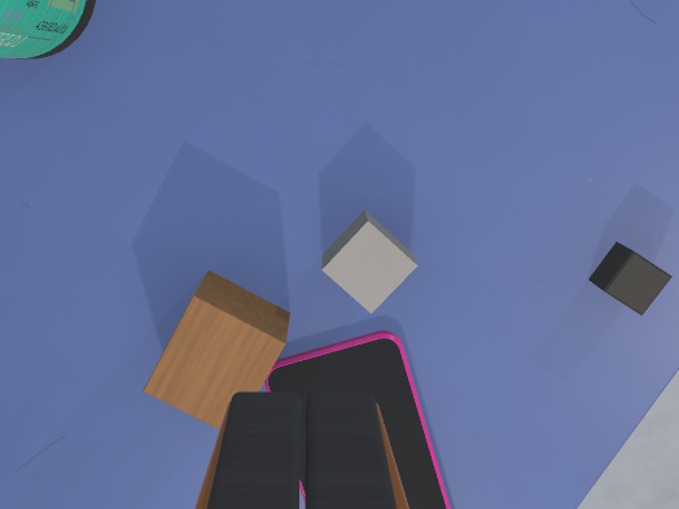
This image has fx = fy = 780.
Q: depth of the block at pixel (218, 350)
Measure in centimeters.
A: 34.9 cm
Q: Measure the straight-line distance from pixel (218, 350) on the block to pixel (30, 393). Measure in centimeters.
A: 12.5 cm
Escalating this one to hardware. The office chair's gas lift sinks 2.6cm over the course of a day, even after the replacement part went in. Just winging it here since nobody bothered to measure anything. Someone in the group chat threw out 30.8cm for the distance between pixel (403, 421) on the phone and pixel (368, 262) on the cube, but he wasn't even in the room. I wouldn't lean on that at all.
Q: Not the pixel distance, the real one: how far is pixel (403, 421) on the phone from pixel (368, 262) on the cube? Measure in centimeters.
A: 9.5 cm
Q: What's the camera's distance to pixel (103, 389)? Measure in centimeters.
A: 40.3 cm
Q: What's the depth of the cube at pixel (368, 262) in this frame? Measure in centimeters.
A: 35.9 cm
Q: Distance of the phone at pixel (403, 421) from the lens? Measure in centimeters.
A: 40.2 cm
